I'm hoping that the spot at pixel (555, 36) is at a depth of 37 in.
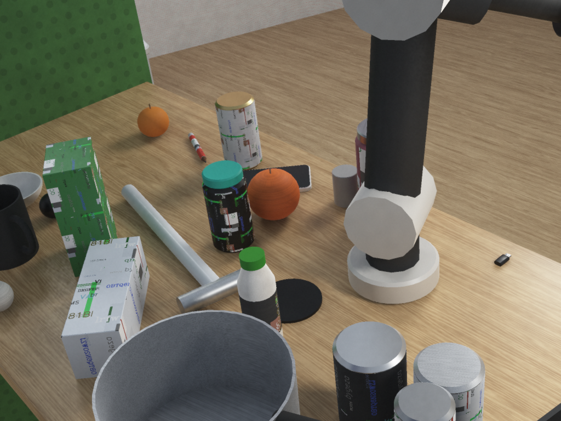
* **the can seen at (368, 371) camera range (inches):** 29
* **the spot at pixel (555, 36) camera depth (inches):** 141.3
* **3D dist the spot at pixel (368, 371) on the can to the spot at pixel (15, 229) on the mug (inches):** 24.4
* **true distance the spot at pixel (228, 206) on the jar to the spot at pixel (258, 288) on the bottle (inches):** 8.1
